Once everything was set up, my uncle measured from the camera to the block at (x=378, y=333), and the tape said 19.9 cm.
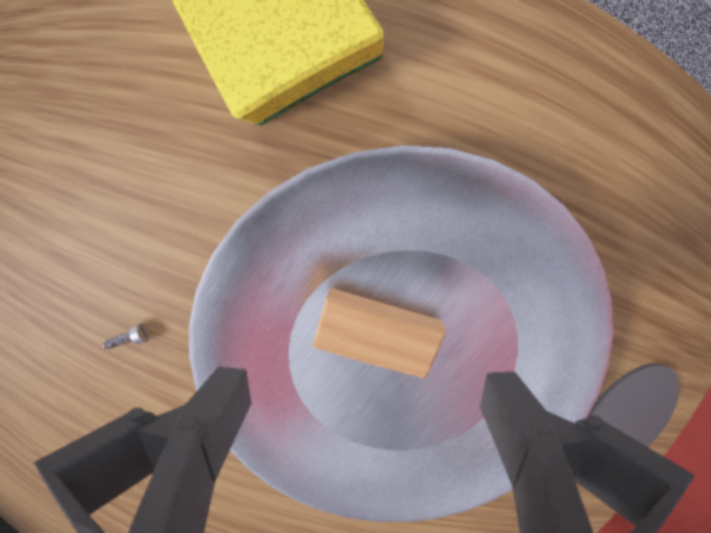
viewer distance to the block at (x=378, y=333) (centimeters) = 19.9
